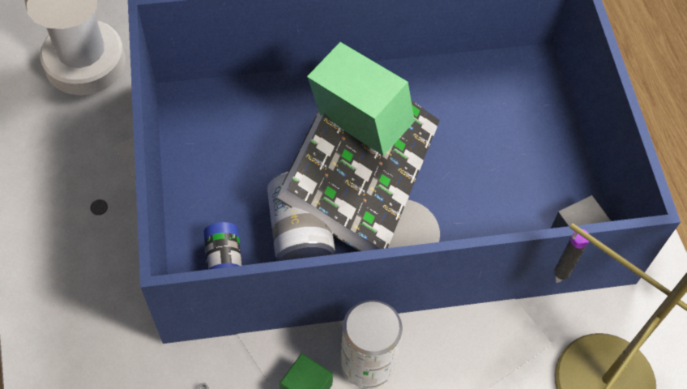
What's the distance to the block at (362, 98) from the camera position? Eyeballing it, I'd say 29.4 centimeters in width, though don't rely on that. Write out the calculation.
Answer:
Physical size ≈ 13.5 cm
Opposite edges: (315, 67), (408, 127)
Apparent size = √((408 − 315)² + (127 − 67)²) = 111 px
Focal length ≈ 960 px
Distance from the camera = focal length × physical size ÷ apparent size = 960 × 13.5 ÷ 111 = 116.8 cm
